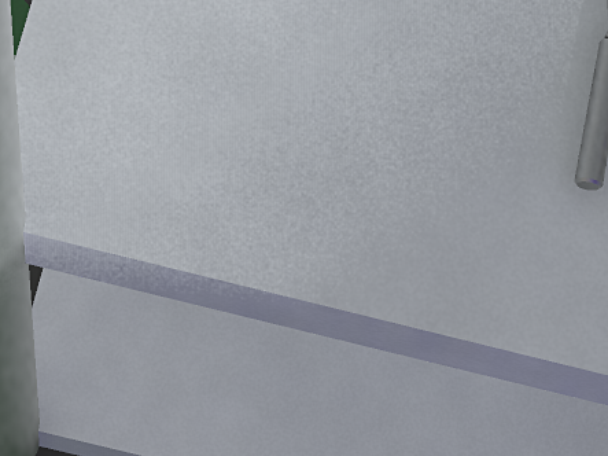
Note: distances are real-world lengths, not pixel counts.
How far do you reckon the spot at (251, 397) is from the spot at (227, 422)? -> 8 millimetres
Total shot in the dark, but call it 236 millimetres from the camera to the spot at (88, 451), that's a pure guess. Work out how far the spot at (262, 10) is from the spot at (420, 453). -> 170 millimetres
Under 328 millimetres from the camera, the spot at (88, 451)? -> no
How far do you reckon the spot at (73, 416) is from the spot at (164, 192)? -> 157 millimetres
